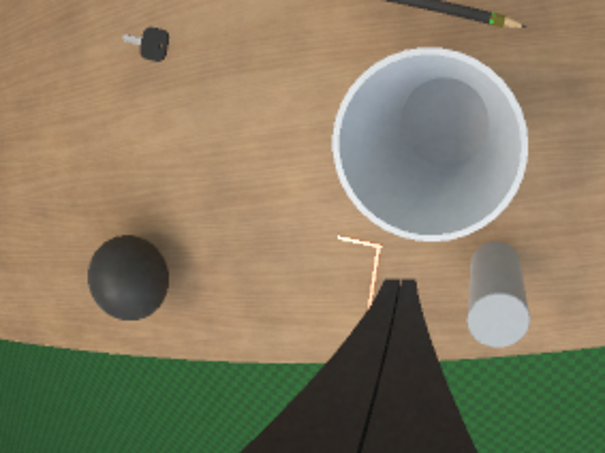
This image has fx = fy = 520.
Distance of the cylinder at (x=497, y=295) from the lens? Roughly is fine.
approximately 10 inches
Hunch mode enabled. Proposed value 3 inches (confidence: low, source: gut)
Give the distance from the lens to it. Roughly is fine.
approximately 10 inches
